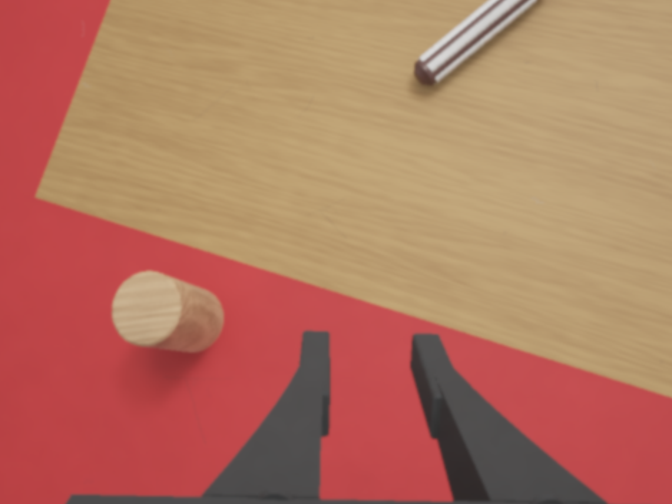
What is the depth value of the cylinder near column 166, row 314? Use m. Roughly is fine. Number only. 0.25
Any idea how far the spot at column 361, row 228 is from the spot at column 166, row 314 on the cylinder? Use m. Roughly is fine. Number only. 0.09
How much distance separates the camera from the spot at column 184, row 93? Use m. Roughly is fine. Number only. 0.32
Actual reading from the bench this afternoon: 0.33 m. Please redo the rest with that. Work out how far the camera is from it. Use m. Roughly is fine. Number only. 0.33
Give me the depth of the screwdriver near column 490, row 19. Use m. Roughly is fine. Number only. 0.29
